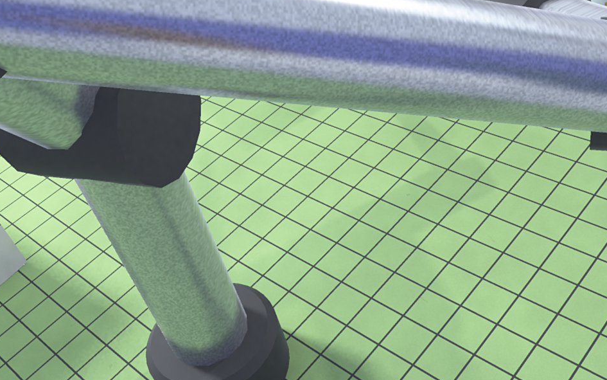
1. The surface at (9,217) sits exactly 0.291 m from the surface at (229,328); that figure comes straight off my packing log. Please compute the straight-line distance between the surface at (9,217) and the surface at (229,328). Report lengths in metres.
Straight line: 0.291 m.
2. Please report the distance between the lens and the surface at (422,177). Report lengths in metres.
0.504 m.
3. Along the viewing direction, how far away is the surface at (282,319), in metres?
That's 0.437 m.
